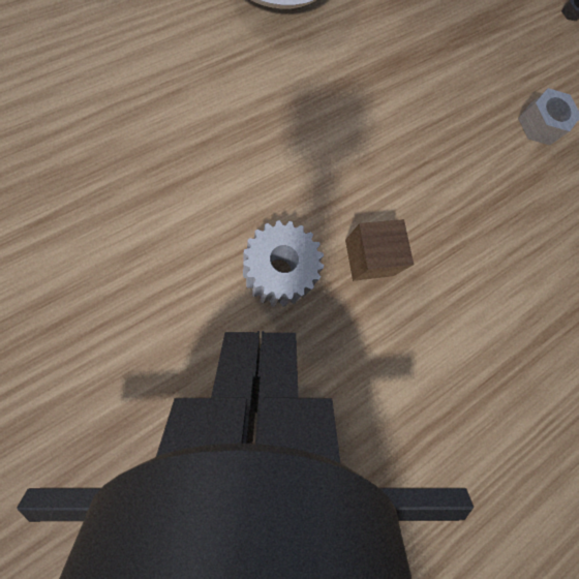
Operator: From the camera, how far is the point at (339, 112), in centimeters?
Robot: 19.8
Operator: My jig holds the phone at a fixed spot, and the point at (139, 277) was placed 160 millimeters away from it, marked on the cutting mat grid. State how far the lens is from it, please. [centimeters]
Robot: 16
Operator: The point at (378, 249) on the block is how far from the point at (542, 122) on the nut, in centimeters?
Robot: 13.5
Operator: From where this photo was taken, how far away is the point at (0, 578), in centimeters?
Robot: 13.1
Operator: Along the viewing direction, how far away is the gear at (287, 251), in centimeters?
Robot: 15.7
